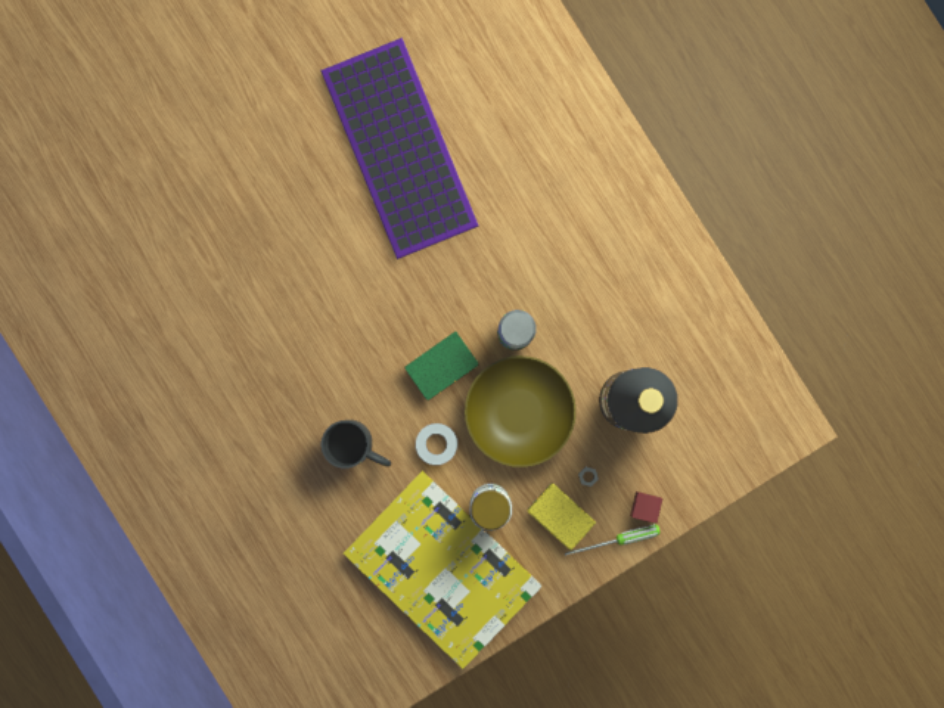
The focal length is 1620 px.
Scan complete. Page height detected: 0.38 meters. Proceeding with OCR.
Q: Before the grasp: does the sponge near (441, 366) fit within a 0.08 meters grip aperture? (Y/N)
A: Y.
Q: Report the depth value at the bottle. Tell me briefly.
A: Depth: 2.07 meters.
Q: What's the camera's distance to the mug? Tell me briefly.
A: 2.38 meters from the camera.
